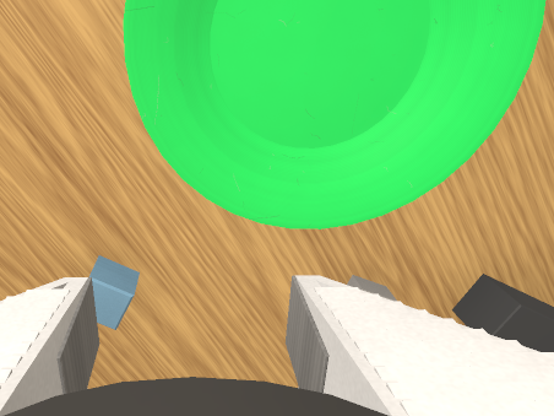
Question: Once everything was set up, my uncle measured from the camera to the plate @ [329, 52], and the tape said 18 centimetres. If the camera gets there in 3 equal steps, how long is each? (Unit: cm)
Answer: 6 cm

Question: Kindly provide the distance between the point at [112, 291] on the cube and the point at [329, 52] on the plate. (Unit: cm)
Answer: about 14 cm

